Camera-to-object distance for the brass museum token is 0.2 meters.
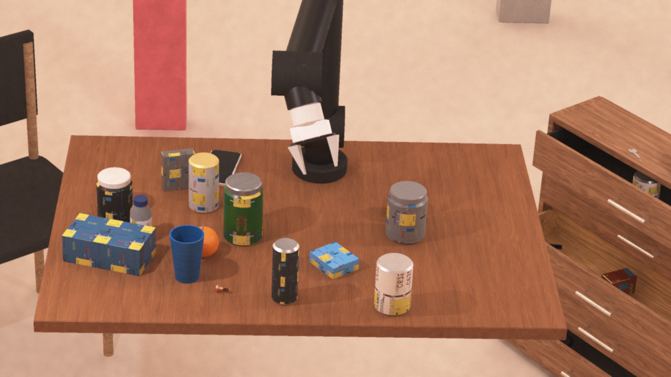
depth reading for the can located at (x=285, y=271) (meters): 3.5
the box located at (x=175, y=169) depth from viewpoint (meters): 3.9
